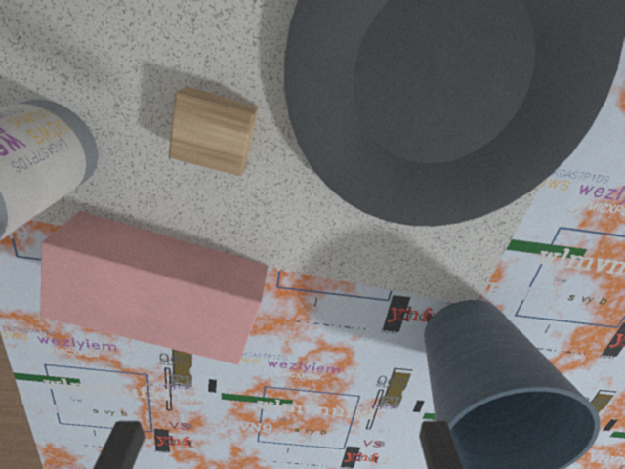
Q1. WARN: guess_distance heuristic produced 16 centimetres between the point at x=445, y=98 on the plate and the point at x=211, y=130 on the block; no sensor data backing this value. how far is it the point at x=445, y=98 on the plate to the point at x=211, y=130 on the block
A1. 13.1 centimetres

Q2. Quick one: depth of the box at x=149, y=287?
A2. 23.3 centimetres

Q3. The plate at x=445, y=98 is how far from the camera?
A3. 21.8 centimetres

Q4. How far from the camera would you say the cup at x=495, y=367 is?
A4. 22.3 centimetres

